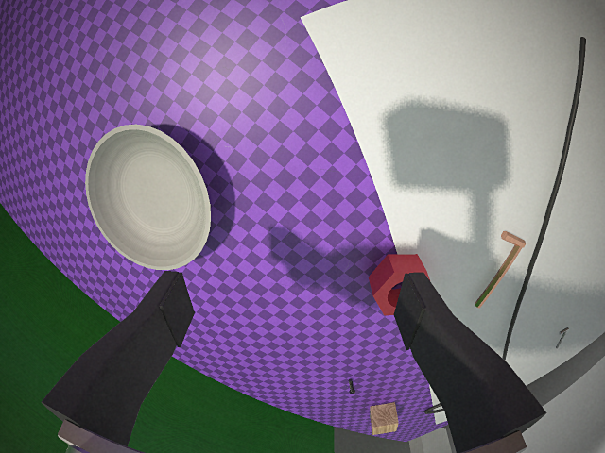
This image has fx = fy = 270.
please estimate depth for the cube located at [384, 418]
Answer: about 10.3 inches
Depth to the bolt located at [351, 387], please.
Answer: about 9.9 inches
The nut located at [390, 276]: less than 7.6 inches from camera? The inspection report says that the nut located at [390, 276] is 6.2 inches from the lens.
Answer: yes
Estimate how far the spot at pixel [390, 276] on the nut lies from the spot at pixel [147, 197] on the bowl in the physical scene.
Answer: about 6.5 inches
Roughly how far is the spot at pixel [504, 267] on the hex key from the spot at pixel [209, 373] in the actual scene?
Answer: about 12.3 inches
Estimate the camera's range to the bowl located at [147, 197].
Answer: about 6.3 inches
